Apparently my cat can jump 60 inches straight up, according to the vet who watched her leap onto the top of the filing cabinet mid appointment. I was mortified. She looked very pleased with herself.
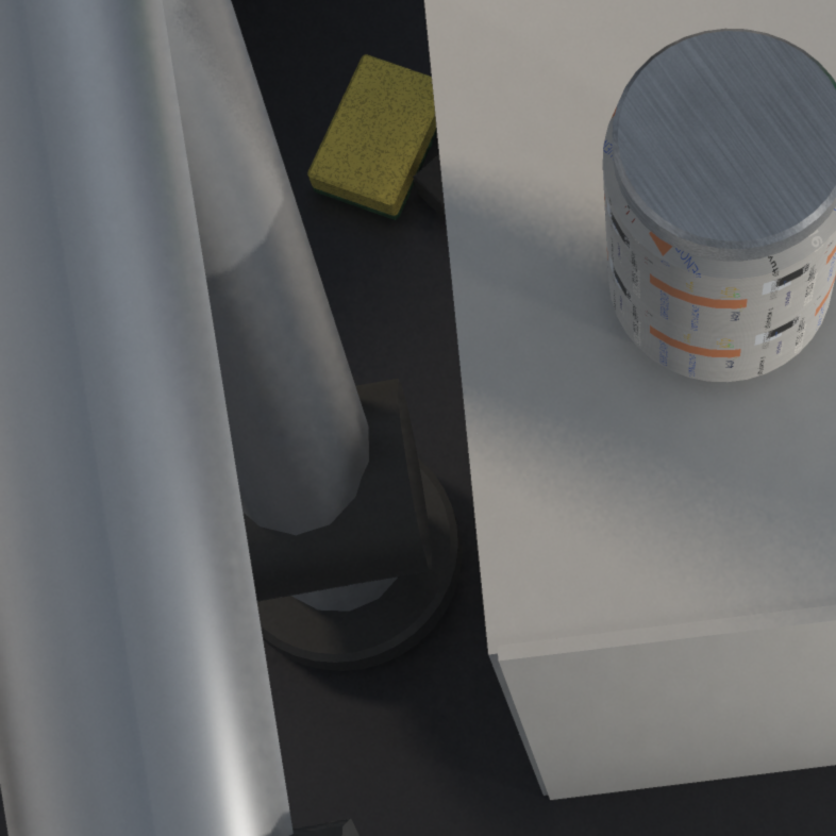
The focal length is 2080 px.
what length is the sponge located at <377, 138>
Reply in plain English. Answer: The longest visible dimension of the sponge located at <377, 138> is 3.7 inches.
